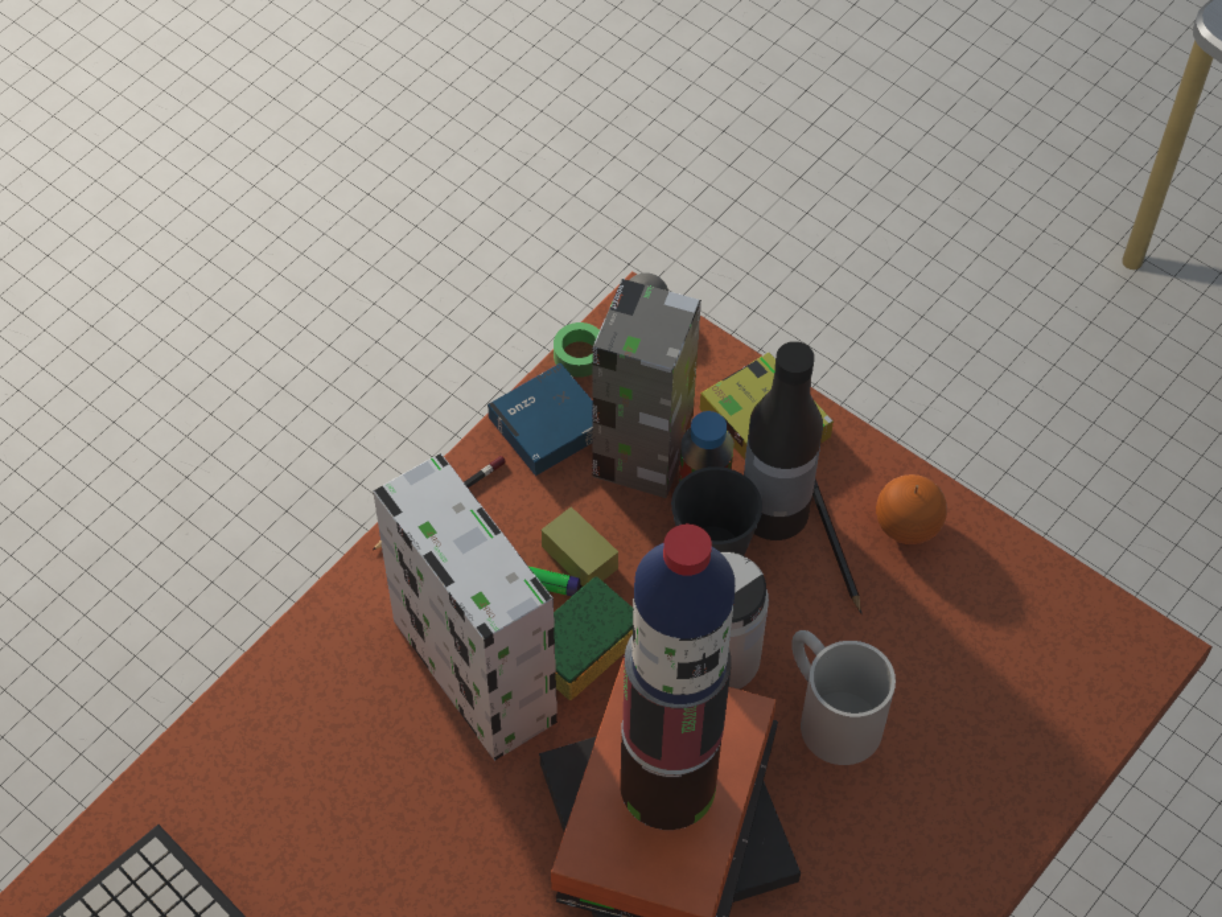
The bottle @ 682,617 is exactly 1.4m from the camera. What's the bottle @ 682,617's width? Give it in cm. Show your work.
Depth = 140.0 cm, as given
Opposite edges: (633, 612), (731, 616)
Apparent span = sqrt((731 - 633)**2 + (616 - 612)**2) = 98 px
Focal length ~ 2210 px
Actual span = depth * apparent span / focal length = 140.0 * 98 / 2210 = 6.2 cm
